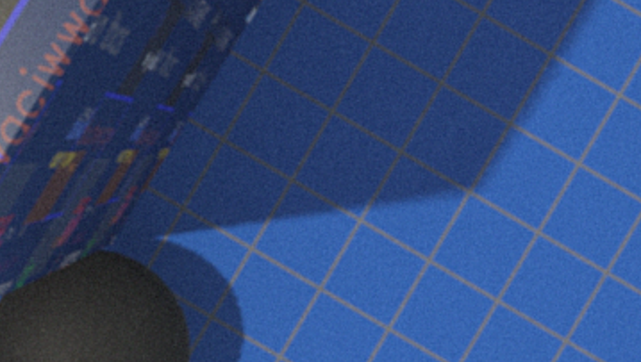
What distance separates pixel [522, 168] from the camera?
About 0.377 metres
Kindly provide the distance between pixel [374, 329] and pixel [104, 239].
About 0.066 metres
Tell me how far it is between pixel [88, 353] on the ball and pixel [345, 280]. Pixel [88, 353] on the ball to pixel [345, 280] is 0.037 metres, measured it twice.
0.037 metres
